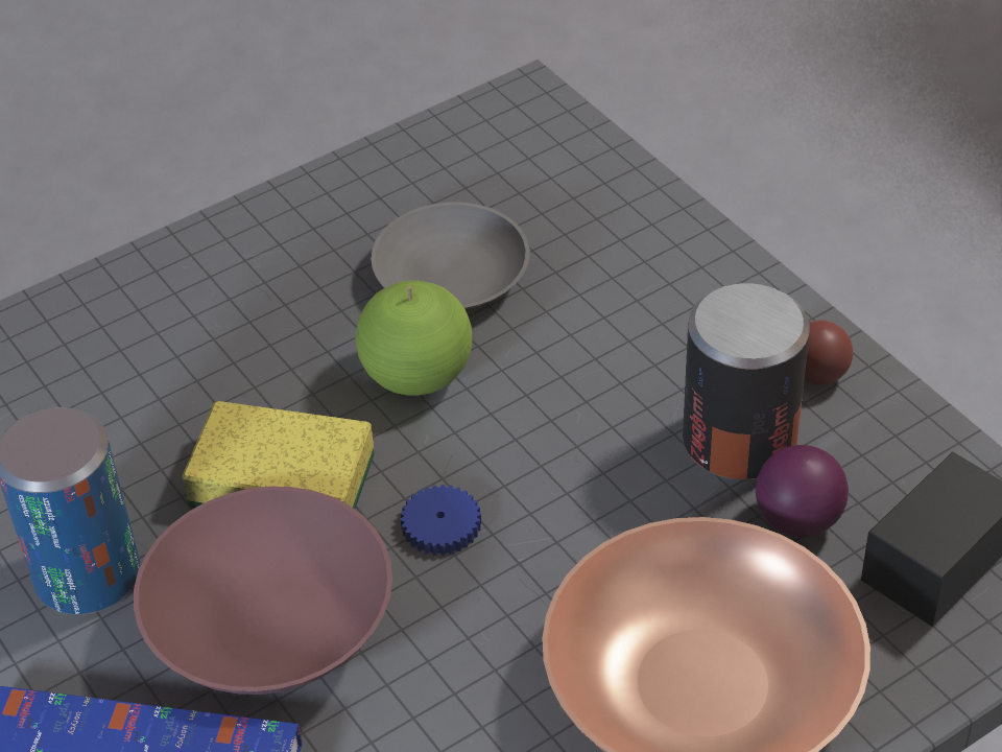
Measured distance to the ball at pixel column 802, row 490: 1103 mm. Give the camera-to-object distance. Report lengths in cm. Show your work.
Distance ≈ 110.3 cm (as stated)
There's nothing to calculate: the depth is 110.3 cm.
